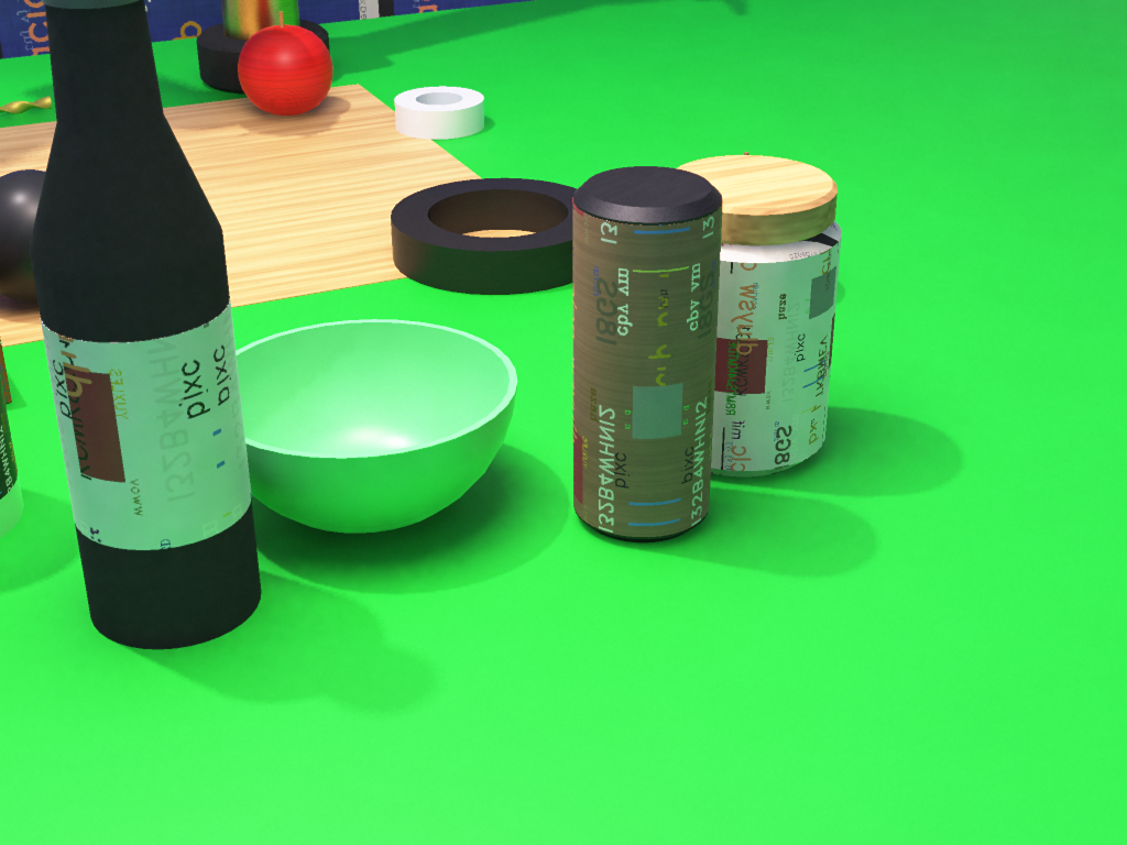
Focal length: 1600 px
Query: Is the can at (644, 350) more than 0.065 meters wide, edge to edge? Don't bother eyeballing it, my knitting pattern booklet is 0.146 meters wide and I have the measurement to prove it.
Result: no
